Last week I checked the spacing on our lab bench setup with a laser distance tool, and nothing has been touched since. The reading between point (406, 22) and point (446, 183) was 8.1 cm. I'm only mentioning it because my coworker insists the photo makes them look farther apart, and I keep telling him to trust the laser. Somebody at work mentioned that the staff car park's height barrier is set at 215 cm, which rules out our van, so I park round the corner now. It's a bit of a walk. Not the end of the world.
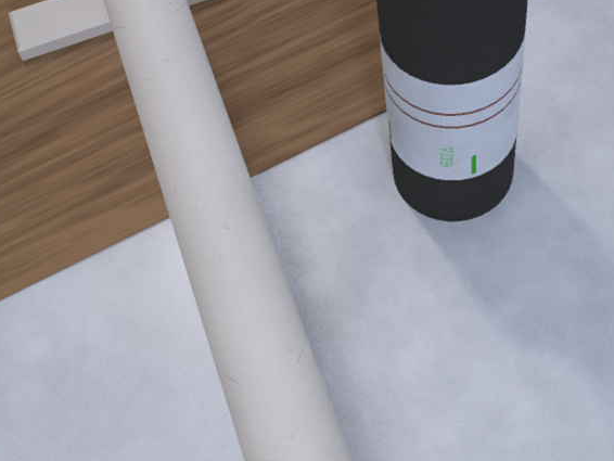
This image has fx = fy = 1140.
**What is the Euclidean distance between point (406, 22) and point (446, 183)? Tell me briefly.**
It's 8.1 cm, as stated.

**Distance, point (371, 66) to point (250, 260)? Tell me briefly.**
26 cm

